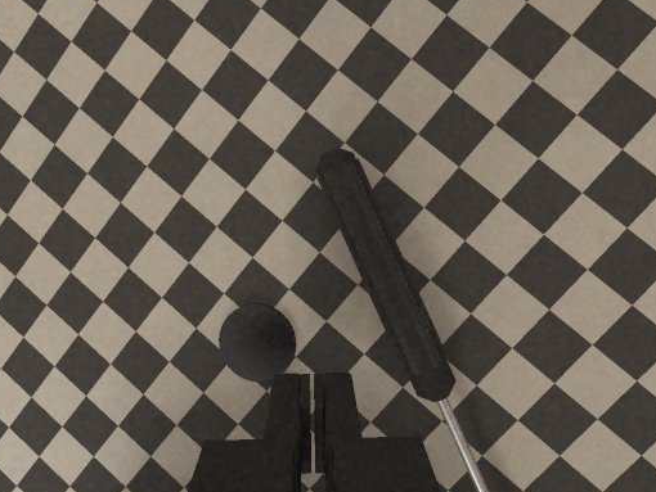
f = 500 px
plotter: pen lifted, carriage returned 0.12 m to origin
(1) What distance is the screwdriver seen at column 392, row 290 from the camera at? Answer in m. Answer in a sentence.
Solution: The distance between the lens and the screwdriver seen at column 392, row 290 is 0.14 m.
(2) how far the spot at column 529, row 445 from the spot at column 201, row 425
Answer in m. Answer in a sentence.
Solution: The direct distance between the spot at column 529, row 445 and the spot at column 201, row 425 works out to 0.1 m.
